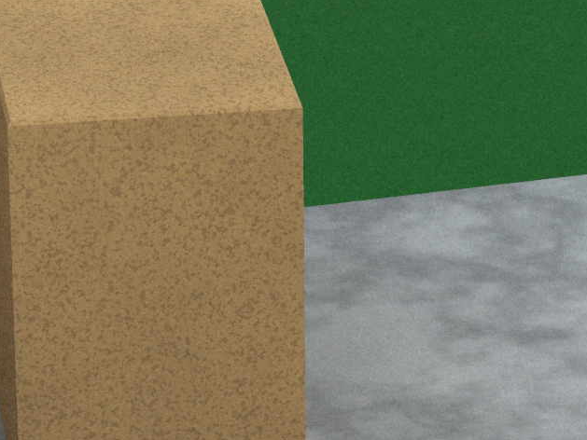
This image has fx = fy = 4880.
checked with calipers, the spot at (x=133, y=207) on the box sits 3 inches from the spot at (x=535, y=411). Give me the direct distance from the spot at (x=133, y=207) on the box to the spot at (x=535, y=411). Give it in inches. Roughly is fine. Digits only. 3
